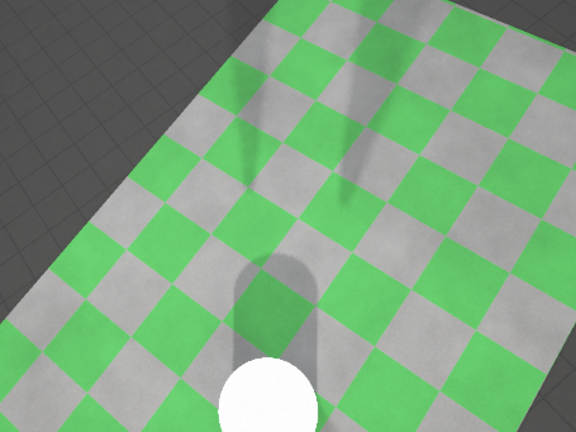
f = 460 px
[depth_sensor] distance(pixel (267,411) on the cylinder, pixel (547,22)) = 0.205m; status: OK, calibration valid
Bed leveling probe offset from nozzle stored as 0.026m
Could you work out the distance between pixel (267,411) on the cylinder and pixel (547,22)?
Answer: 0.205m
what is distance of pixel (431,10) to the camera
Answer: 0.223m
